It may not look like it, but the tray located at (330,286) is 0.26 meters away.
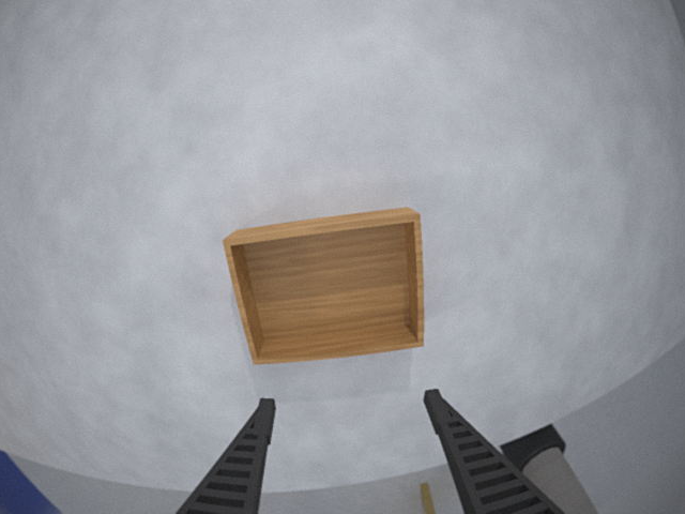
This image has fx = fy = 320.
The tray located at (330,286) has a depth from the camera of 0.26 meters.
